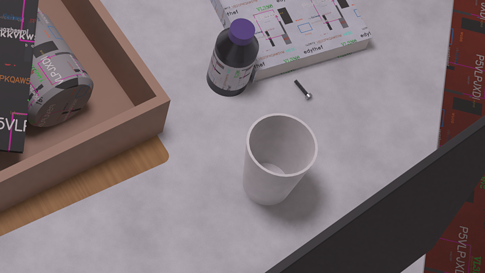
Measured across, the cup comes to 0.08 m.
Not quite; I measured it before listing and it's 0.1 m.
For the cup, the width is 0.1 m.
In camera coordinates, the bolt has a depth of 2.15 m.
